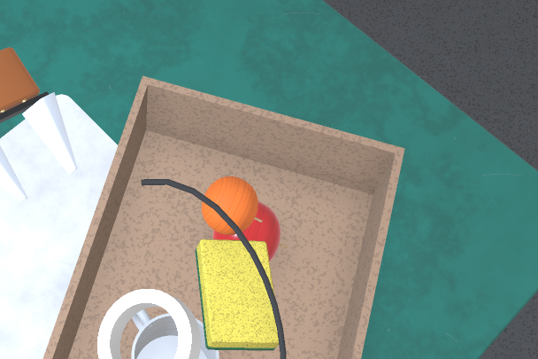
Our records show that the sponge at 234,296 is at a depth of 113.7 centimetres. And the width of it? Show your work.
Depth = 113.7 cm (your figure)
Edges: (200, 299), (266, 291)
Apparent size = √((266 − 200)² + (299 − 291)²) = 66 px
Focal length ≈ 1050 px
Real size = depth × apparent size ÷ focal length = 113.7 × 66 ÷ 1050 = 7.1 cm
